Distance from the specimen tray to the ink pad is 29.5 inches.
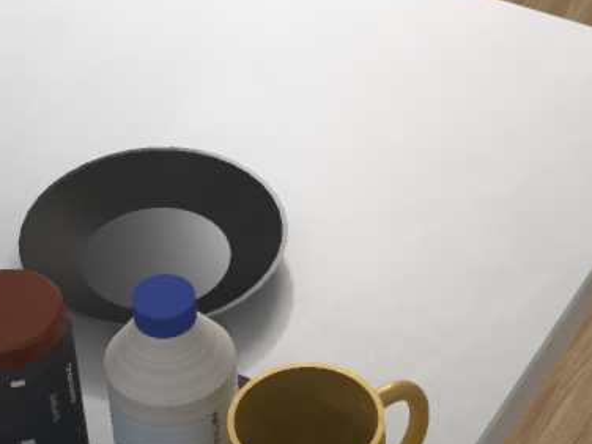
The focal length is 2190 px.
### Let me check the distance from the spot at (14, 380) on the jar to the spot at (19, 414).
That's roughly 0.9 inches.

